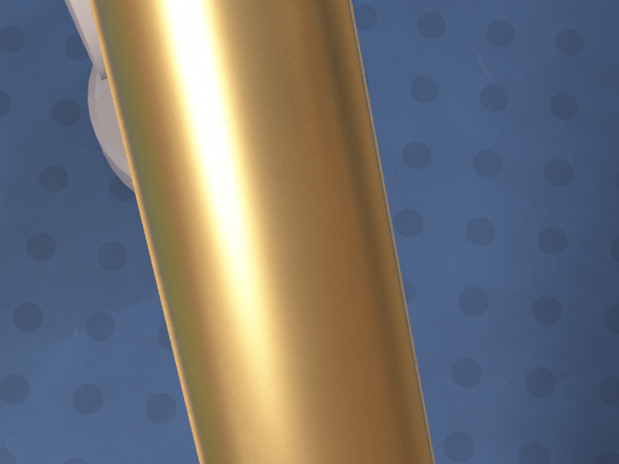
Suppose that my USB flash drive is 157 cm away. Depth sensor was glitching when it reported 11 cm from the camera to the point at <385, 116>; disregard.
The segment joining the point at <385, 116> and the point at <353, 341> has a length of 38 cm.
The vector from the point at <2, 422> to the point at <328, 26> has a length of 40 cm.
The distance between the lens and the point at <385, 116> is 72 cm.
